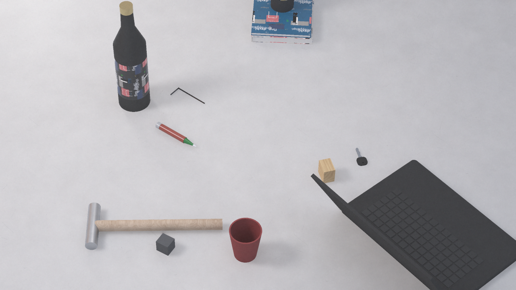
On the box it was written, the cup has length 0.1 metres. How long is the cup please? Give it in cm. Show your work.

Real size ≈ 10.0 cm (your figure)
There's nothing to calculate: the length is 10.0 cm.
